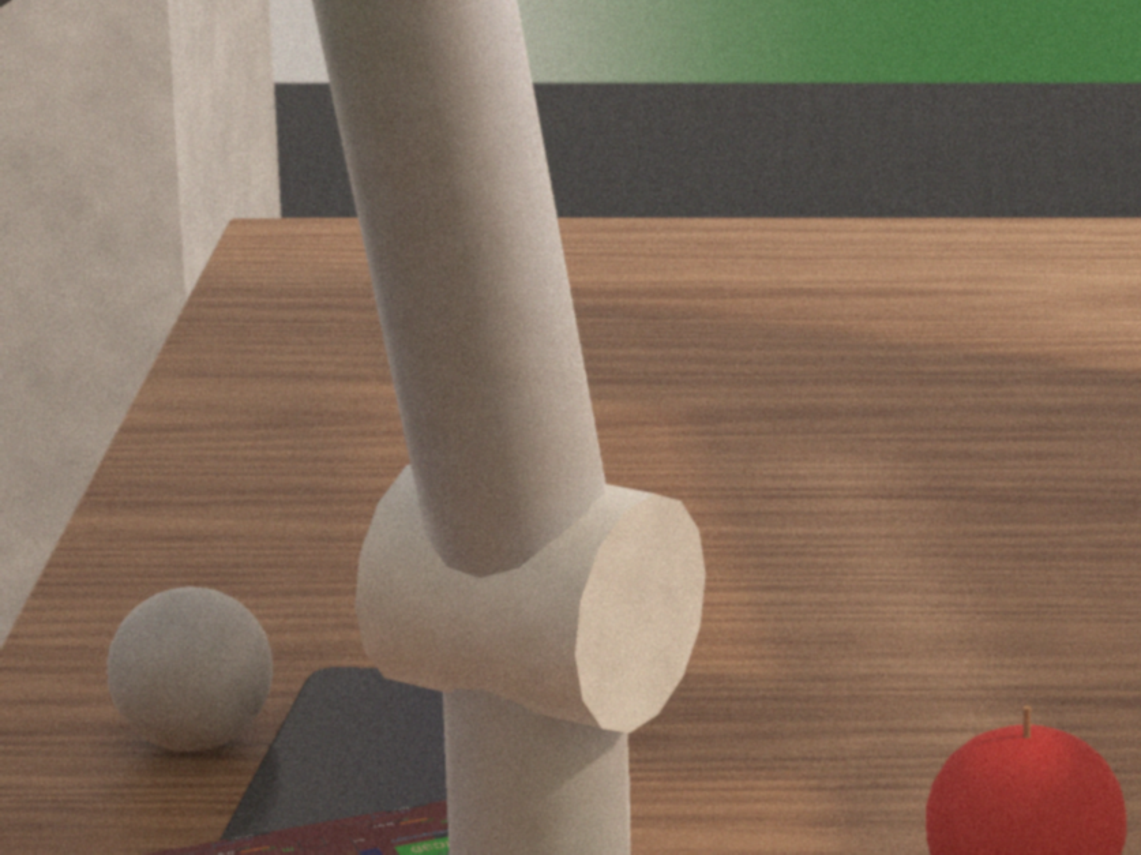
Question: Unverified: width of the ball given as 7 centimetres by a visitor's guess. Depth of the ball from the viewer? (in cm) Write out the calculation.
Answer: Real size ≈ 5.5 cm
Edges: (108, 669), (271, 669)
Size in pixels = 271 - 108 = 163 px
Focal length ≈ 4070 px
Distance from the camera = focal length · real size / size in pixels = 4070 · 5.5 / 163 = 137.3 cm
